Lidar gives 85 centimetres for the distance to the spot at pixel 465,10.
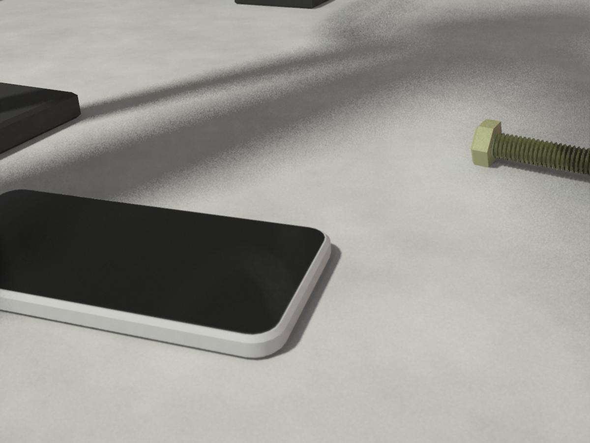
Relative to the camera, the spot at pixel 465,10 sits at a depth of 85 centimetres.
